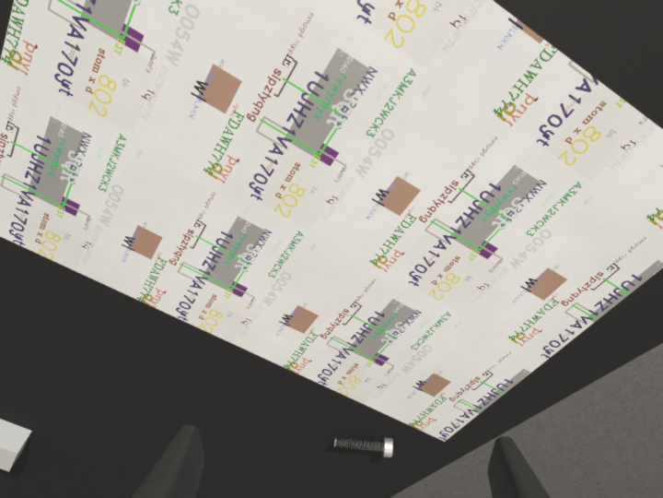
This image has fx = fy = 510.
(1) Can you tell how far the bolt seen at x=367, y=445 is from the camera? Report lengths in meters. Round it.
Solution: 0.32 metres
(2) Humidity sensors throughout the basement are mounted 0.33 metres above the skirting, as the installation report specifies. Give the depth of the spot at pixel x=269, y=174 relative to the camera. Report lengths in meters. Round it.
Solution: 0.23 metres
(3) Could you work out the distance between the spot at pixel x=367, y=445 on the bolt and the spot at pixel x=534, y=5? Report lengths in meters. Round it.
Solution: 0.26 metres
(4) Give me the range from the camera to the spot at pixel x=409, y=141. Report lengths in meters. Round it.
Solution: 0.22 metres
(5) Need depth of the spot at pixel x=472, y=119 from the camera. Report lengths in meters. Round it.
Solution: 0.21 metres
